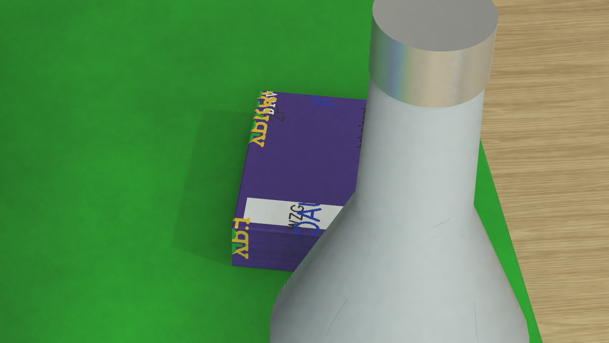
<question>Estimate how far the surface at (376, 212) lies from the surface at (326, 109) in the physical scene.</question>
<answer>approximately 0.367 m</answer>
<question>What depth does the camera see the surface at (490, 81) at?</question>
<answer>approximately 2.129 m</answer>
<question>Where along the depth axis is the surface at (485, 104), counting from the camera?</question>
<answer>approximately 2.091 m</answer>
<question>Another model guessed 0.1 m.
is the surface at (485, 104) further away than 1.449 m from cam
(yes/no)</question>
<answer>yes</answer>
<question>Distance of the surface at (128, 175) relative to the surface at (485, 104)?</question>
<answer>approximately 1.404 m</answer>
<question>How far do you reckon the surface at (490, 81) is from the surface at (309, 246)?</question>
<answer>approximately 1.489 m</answer>
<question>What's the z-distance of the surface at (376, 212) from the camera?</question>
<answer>approximately 0.372 m</answer>
